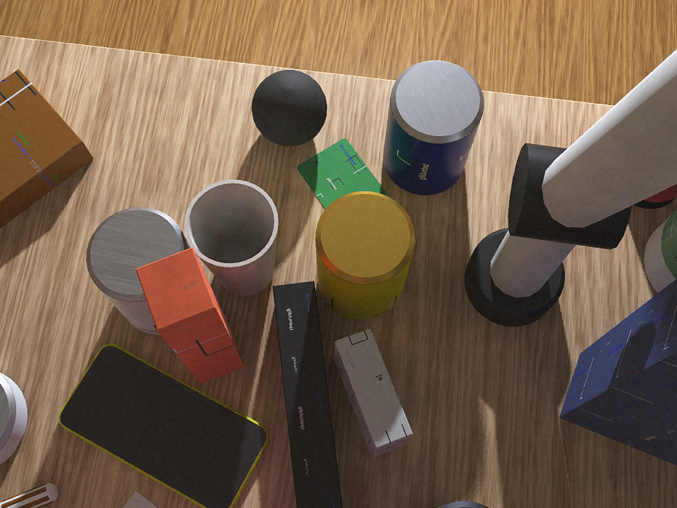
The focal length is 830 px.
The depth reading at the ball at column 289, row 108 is 70.2 cm.
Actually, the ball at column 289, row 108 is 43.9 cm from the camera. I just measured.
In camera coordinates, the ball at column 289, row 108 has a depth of 43.9 cm.
